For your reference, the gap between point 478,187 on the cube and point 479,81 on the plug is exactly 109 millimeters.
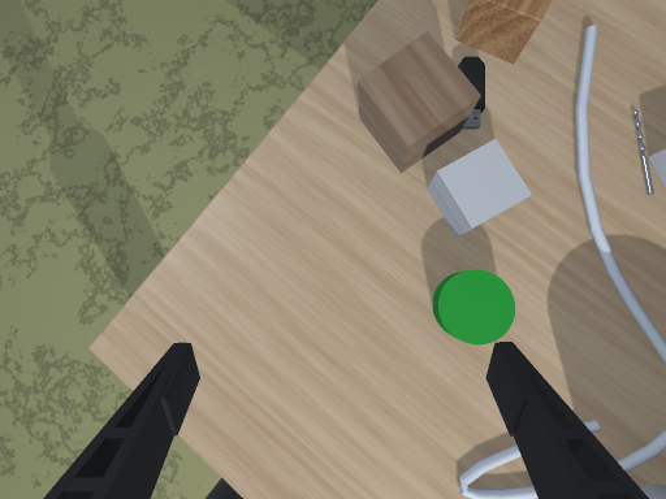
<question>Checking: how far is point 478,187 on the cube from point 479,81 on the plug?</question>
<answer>109 millimeters</answer>
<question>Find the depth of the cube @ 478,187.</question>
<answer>Roughly 282 millimeters</answer>
